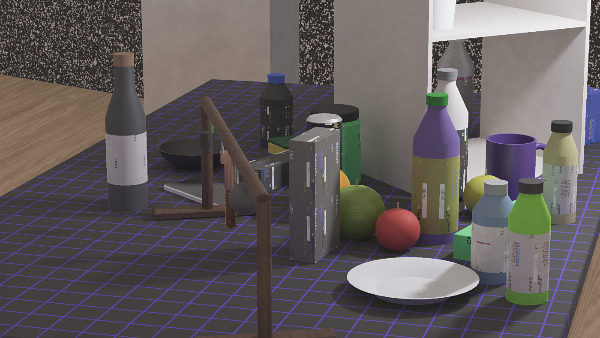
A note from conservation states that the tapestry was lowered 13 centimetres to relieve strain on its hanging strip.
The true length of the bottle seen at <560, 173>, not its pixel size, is 15 centimetres.
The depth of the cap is 207 centimetres.
